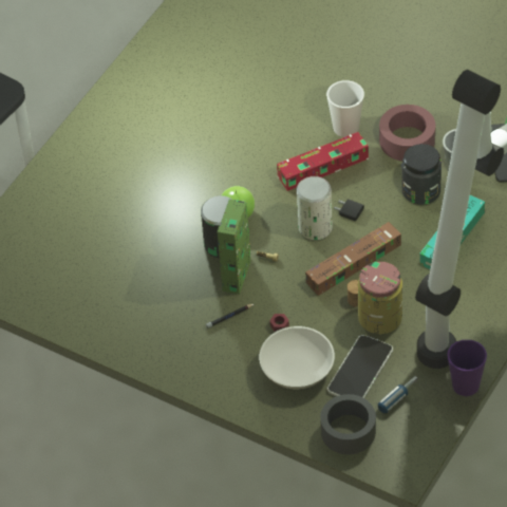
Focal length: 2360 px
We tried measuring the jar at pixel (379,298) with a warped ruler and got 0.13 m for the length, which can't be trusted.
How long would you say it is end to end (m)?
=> Somewhere around 0.14 m.
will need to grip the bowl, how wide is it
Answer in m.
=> About 0.14 m across.
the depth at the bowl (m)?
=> I'd say 4.46 m.
